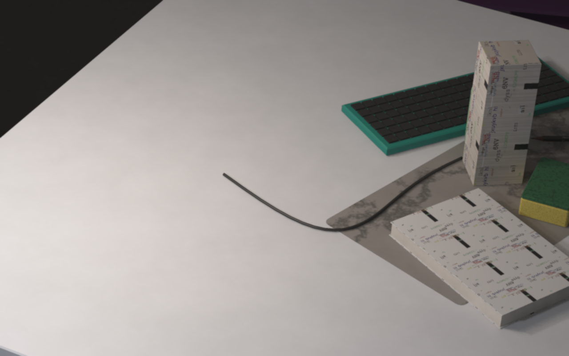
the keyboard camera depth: 2.39 m
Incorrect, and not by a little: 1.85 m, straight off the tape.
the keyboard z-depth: 1.85 m
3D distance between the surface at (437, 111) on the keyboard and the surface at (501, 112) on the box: 0.16 m
